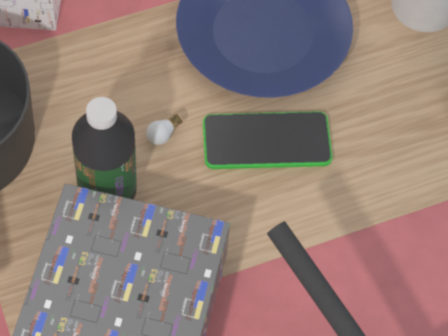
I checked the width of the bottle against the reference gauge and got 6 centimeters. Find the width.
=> 6 centimeters
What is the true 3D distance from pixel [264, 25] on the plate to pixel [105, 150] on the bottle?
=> 31 centimeters
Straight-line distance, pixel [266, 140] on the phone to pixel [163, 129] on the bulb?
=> 11 centimeters
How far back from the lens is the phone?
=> 132 centimeters
